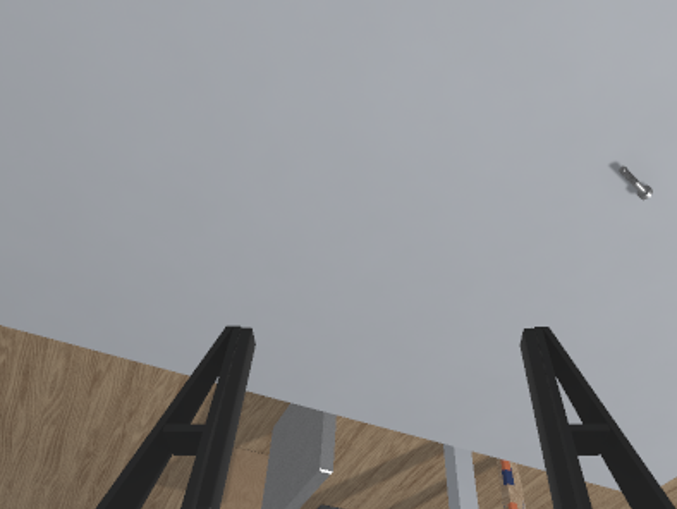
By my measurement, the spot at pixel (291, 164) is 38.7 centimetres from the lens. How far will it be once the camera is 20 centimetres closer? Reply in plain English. It works out to 18.7 centimetres.
